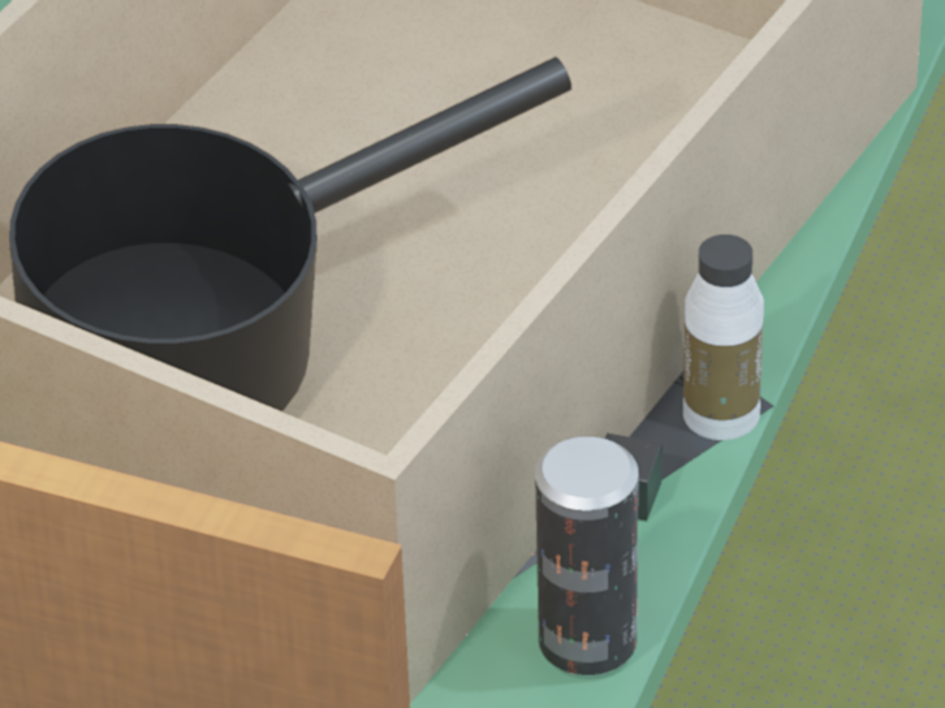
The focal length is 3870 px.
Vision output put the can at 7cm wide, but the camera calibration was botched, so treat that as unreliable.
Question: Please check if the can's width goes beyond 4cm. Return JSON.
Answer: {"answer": true}

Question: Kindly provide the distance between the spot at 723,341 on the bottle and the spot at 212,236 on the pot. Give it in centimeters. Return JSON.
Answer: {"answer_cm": 31}

